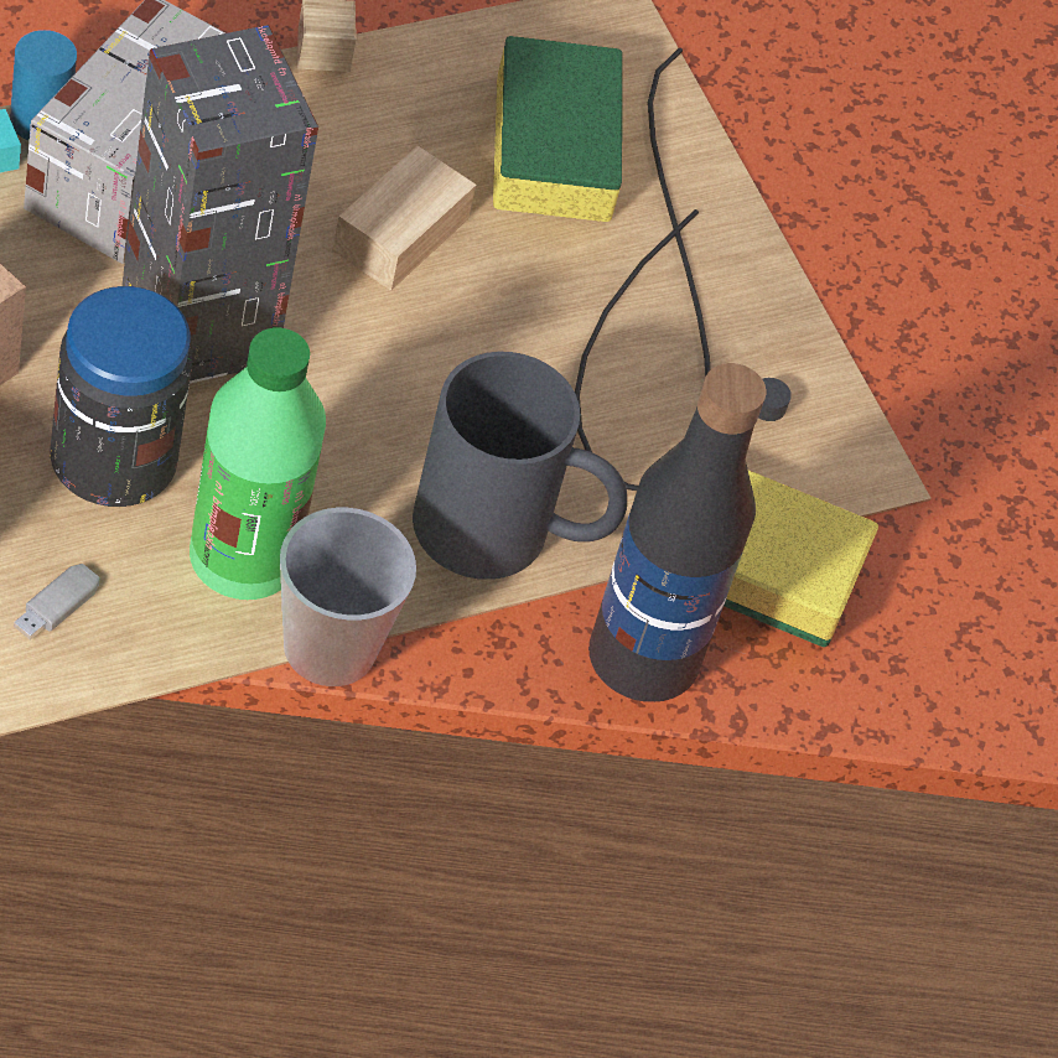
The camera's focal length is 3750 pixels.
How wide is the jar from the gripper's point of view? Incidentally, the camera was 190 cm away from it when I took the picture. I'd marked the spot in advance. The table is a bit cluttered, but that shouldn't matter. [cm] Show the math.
Depth = 190.0 cm (as stated)
Edges: (55, 389), (186, 402)
Span in the image = √((186 - 55)² + (402 - 389)²) = 132 px
True span = depth × span in the image / focal length = 190.0 × 132 / 3750 = 6.7 cm
